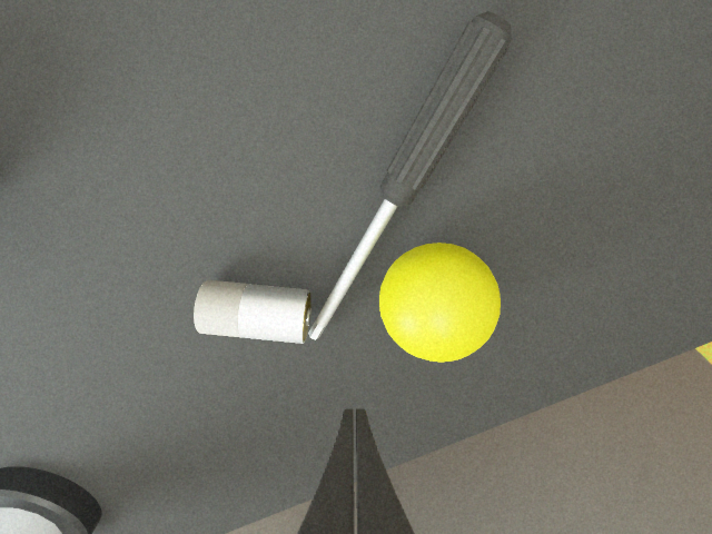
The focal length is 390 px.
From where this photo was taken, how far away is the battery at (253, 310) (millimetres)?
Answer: 175
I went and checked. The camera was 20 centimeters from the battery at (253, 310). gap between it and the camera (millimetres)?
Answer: 200
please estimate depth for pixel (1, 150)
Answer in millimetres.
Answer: 192
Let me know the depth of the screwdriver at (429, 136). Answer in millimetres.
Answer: 161
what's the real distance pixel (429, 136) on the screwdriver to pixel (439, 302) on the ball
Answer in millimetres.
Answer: 69
